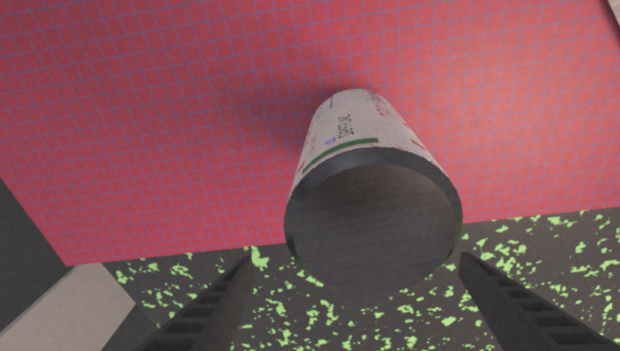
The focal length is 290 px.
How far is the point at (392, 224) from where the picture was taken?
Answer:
0.098 m
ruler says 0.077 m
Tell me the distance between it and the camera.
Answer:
0.077 m
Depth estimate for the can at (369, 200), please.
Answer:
0.074 m
